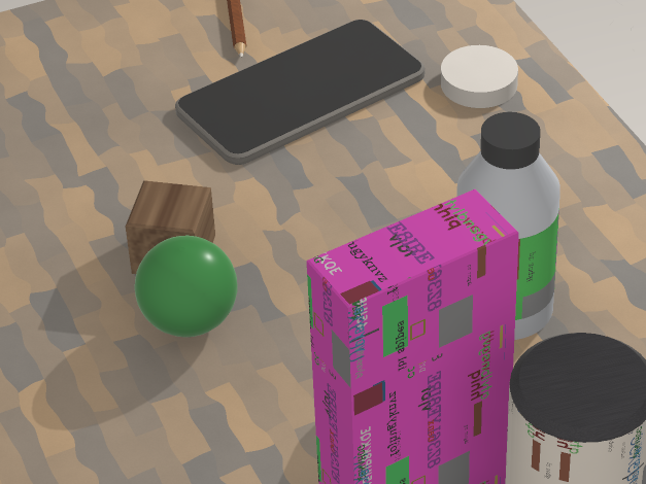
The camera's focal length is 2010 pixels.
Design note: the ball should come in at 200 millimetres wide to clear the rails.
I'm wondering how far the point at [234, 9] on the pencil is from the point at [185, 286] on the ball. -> about 296 millimetres
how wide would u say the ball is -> about 52 millimetres
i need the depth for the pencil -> about 1274 millimetres
